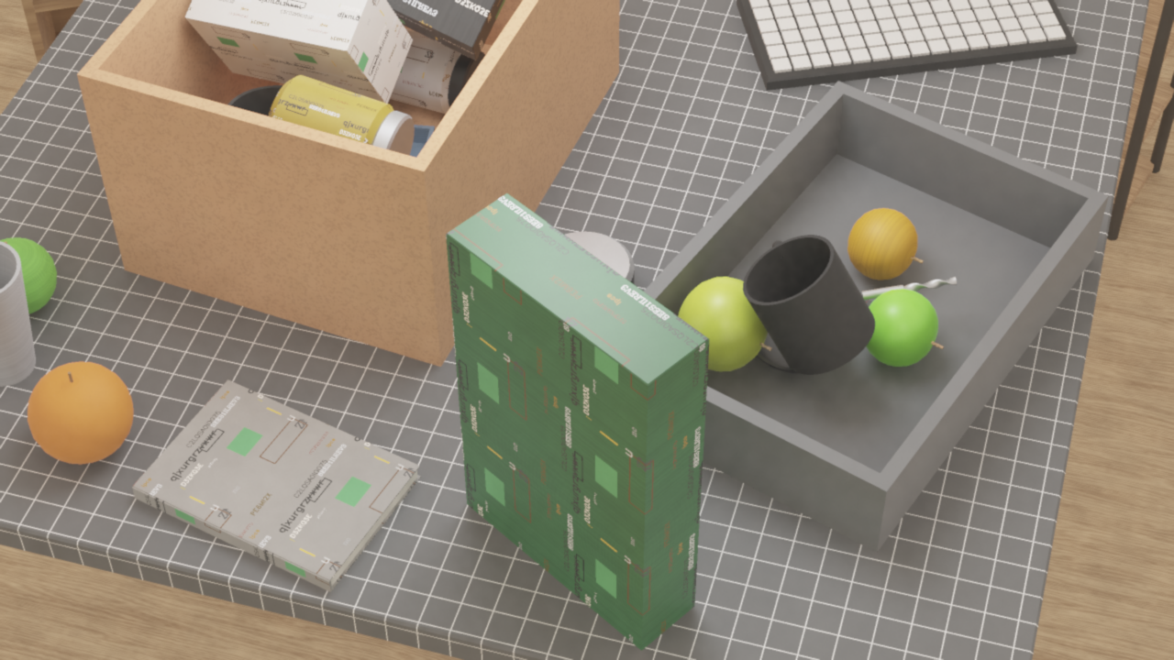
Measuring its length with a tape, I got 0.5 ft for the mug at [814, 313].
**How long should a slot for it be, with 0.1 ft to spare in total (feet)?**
0.6

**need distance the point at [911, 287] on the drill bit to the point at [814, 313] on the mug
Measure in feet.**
0.7

